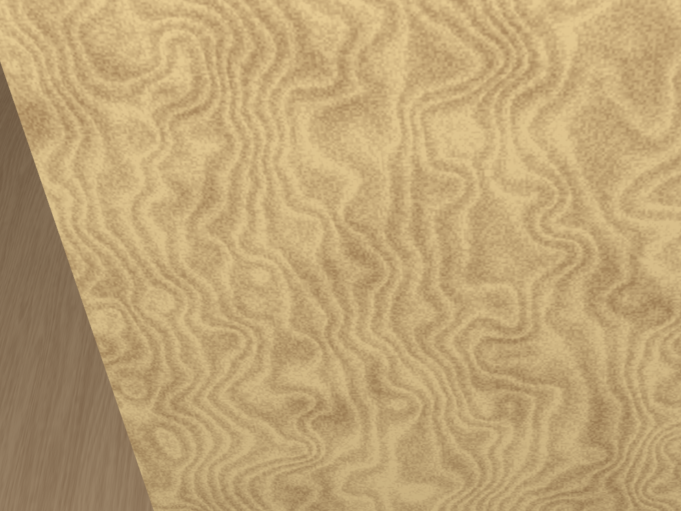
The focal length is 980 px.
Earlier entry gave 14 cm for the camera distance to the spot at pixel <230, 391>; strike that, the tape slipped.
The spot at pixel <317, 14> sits 13.6 cm from the camera.
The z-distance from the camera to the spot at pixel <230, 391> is 18.2 cm.
